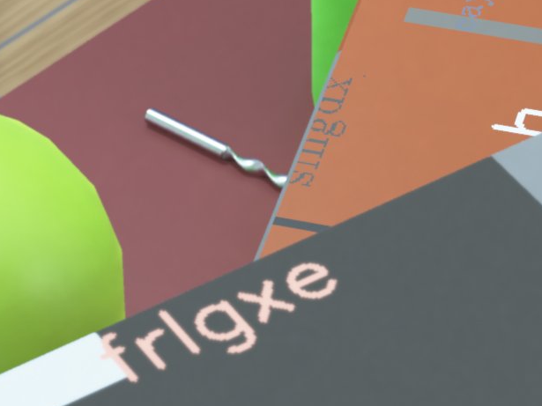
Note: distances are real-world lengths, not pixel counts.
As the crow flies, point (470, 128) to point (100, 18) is 1499 millimeters.
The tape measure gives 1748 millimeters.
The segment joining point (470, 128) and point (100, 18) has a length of 1748 millimeters.
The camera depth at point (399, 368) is 417 millimeters.
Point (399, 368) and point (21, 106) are 600 millimeters apart.
